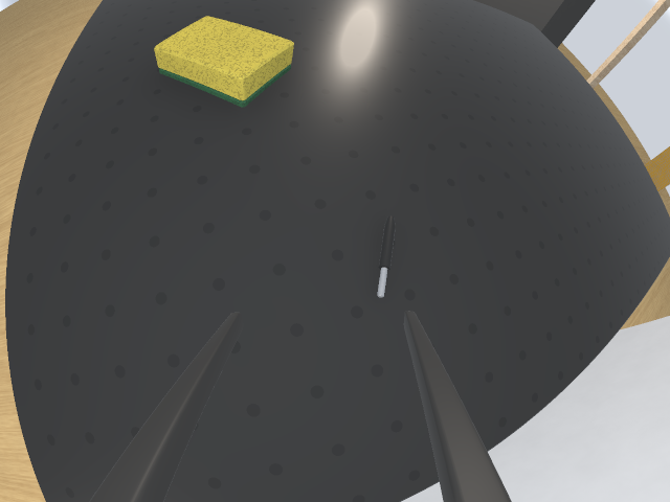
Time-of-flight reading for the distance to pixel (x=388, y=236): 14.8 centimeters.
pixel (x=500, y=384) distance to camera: 13.6 centimeters
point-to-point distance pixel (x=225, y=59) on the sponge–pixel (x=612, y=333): 34.9 centimeters
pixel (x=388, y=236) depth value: 14.8 centimeters
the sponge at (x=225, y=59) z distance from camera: 15.1 centimeters
